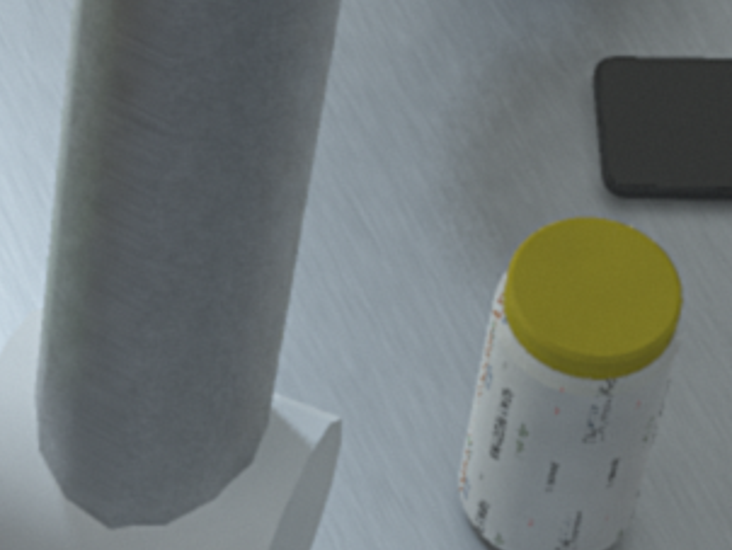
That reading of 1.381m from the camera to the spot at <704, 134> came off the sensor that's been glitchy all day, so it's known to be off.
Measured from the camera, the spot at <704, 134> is 1.577m away.
